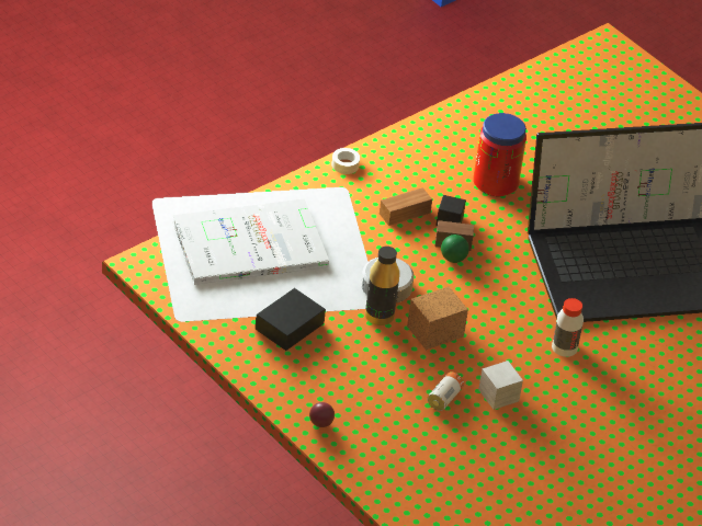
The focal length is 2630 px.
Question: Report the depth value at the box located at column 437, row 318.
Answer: 4.22 m

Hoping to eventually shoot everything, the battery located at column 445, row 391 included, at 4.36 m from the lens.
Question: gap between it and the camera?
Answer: 4.15 m

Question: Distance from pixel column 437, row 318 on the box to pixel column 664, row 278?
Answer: 0.44 m

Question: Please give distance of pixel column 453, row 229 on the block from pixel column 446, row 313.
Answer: 0.24 m

